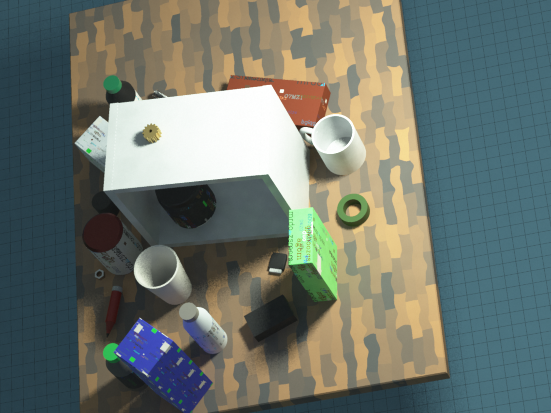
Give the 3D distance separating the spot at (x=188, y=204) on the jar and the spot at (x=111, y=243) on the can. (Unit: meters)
0.14 meters

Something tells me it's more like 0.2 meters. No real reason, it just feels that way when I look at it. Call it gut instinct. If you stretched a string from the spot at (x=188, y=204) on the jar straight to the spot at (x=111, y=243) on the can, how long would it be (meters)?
0.14 meters

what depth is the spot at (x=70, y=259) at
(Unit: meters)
4.07 meters

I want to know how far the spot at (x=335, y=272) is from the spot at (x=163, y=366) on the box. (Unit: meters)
0.36 meters

